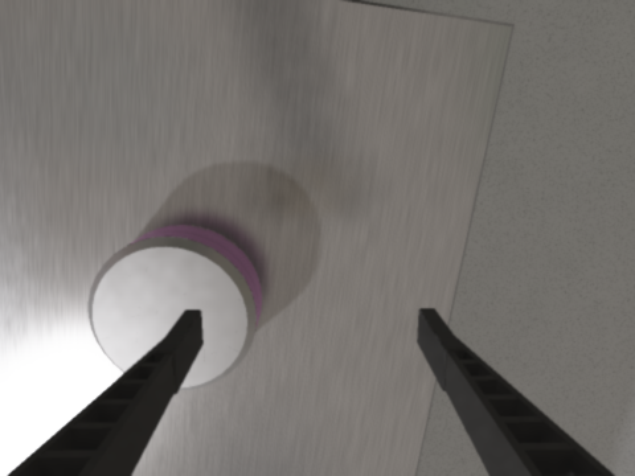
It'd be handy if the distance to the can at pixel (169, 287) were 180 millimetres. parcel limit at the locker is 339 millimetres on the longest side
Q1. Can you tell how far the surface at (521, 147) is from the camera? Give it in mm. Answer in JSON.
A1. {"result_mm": 868}

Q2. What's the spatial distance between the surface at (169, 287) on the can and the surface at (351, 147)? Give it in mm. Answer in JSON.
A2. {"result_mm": 118}

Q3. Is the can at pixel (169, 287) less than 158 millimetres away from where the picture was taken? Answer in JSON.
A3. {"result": false}

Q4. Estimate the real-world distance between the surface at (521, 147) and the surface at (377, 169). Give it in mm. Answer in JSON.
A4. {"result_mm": 746}

